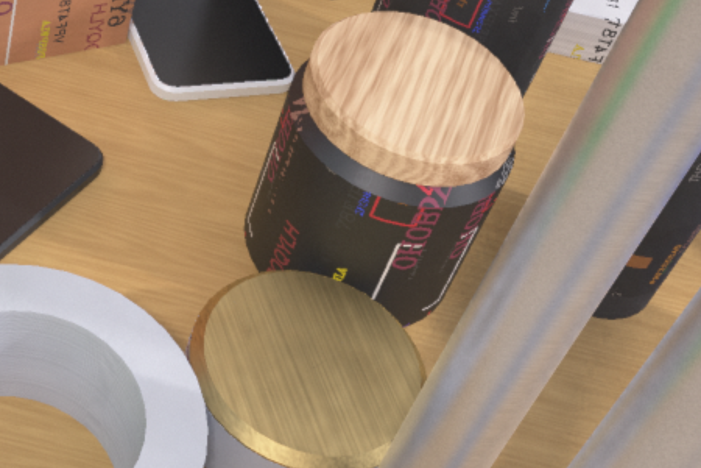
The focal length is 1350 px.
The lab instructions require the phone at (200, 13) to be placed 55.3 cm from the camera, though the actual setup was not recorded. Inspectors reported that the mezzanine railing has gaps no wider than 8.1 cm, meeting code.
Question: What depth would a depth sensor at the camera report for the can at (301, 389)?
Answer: Along the camera's viewing axis, the can at (301, 389) is 45.7 cm out.

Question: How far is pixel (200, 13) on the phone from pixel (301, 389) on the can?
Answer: From pixel (200, 13) on the phone to pixel (301, 389) on the can it is 22.9 cm.

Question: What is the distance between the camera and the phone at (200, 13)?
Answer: Relative to the camera, the phone at (200, 13) sits at a depth of 61.7 cm.

